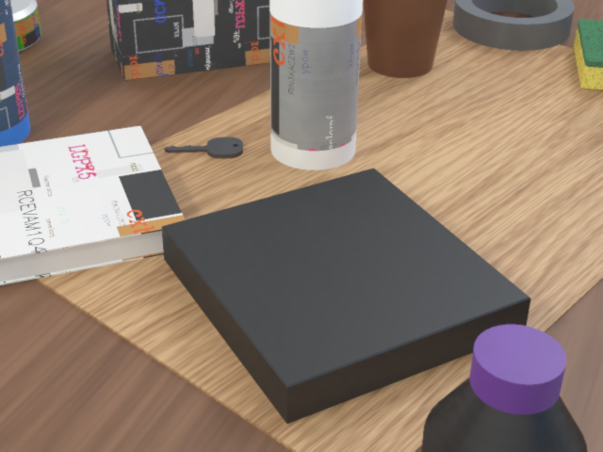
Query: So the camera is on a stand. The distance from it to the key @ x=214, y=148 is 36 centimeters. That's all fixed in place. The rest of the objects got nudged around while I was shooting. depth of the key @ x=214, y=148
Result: 36 centimeters
